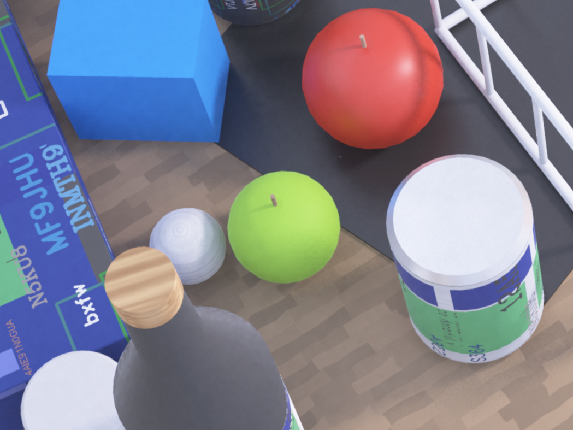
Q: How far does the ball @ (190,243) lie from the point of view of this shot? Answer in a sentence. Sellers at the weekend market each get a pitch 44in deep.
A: Its depth is about 48.6in.
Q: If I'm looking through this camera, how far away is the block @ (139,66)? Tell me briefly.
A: Somewhere near 49.1in.
